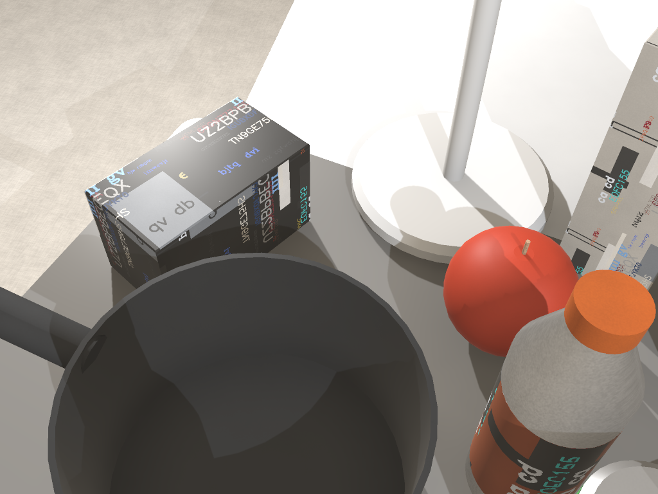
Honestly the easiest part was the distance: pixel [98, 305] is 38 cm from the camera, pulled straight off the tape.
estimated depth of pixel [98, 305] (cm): 38
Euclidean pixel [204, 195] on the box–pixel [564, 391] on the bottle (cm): 19
